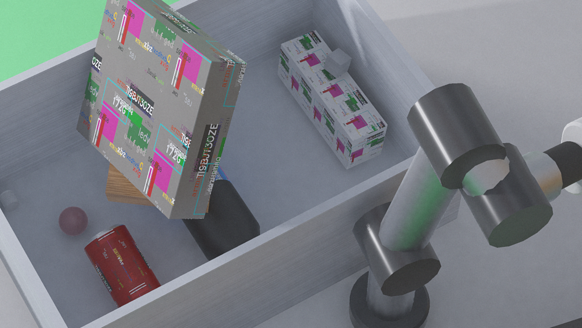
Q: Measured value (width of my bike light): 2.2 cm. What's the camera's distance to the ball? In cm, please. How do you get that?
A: Physical span ~ 4.2 cm
Edges: (58, 221), (87, 221)
Apparent span = 87 - 58 = 29 px
Focal length ~ 1430 px
Depth = focal length * physical span / apparent span = 1430 * 4.2 / 29 = 207.1 cm
